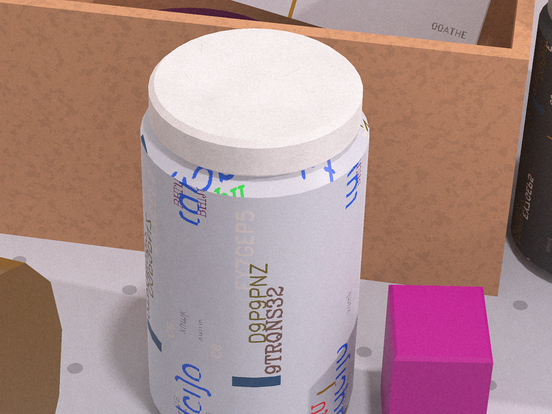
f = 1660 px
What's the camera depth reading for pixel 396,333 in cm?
61
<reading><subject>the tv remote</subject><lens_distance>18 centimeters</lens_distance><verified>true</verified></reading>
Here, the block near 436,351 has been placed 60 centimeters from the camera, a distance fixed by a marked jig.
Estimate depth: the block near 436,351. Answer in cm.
60
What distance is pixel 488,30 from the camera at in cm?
88
